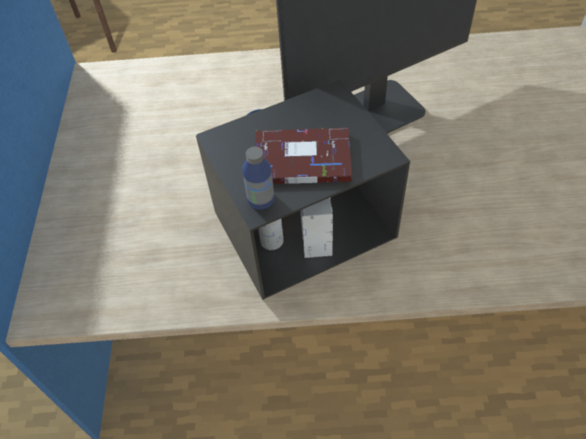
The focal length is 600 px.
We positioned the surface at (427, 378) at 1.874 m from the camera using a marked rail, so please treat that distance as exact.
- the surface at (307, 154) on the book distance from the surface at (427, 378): 1.007 m
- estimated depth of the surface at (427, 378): 1.874 m
